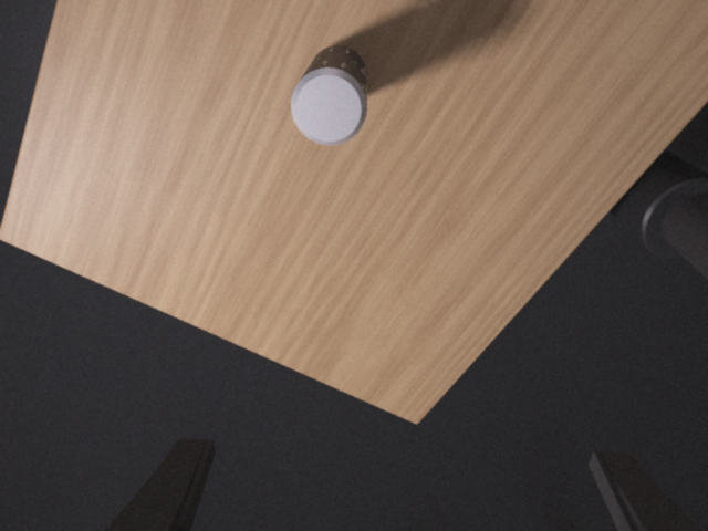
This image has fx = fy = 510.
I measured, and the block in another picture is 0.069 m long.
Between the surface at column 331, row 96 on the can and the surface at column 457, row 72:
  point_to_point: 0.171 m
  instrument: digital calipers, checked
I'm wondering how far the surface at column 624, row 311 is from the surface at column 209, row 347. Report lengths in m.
~1.355 m
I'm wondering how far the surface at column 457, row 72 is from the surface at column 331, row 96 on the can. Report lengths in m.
0.171 m
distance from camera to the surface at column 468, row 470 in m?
~2.003 m
